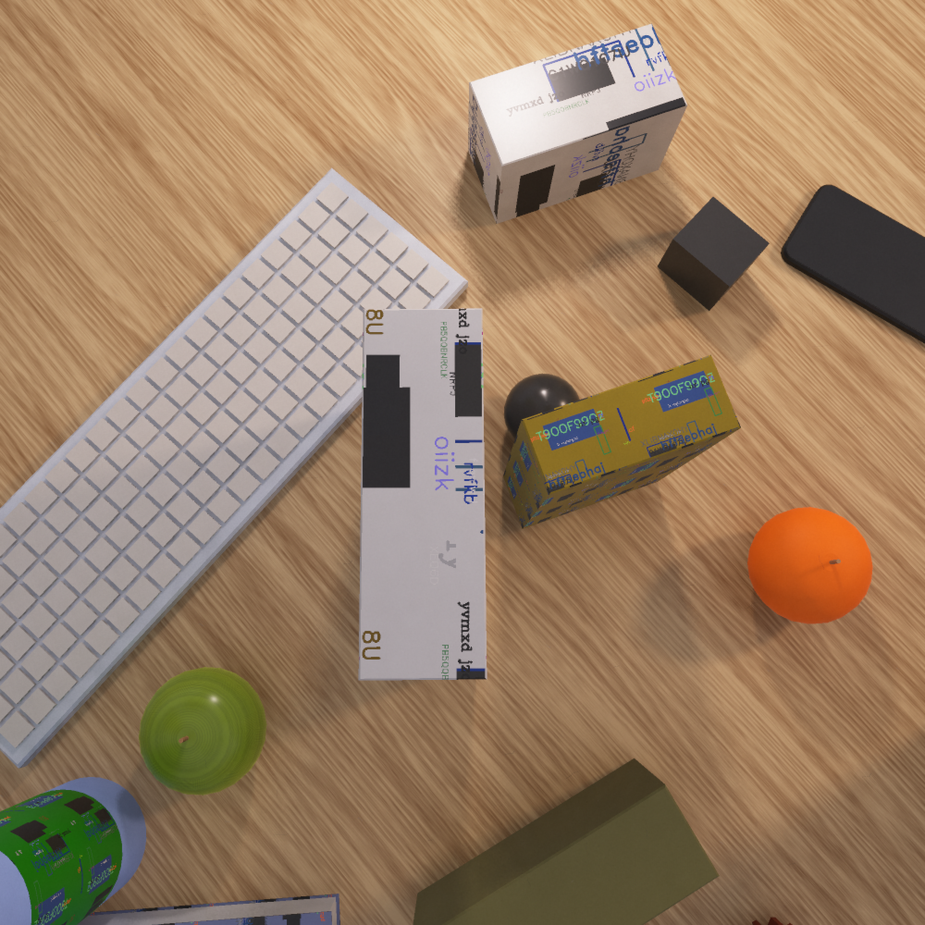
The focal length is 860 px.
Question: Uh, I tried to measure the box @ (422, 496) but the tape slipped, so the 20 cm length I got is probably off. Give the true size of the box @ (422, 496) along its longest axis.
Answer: 17.1 cm

